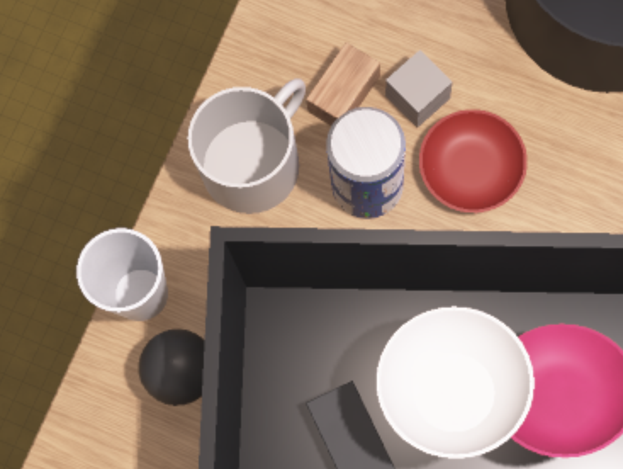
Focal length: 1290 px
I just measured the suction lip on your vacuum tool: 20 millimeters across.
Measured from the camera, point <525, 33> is 1183 millimeters away.
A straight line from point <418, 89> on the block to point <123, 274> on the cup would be 315 millimeters long.
